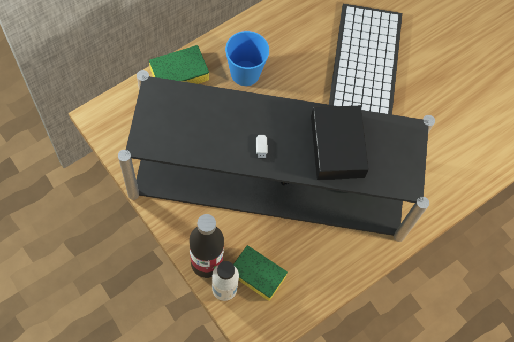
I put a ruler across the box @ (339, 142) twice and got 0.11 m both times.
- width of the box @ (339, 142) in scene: 0.11 m
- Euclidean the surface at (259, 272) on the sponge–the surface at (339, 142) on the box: 0.37 m
